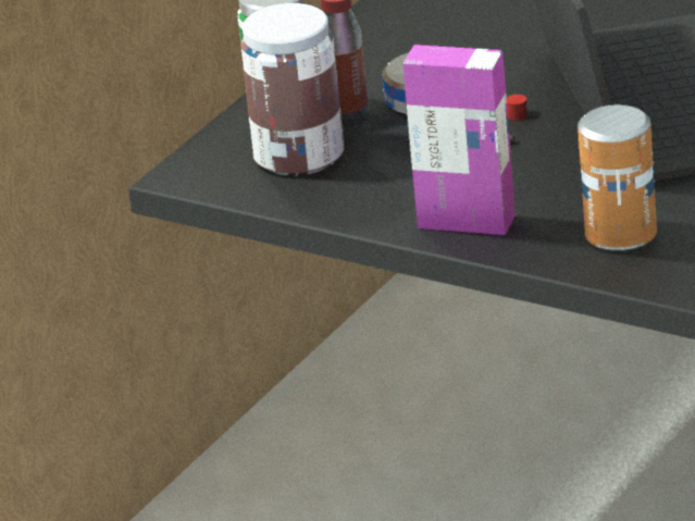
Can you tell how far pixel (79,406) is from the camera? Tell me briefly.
That's 4.36 metres.
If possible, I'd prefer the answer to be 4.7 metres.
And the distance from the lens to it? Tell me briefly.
Maybe 4.36 metres.
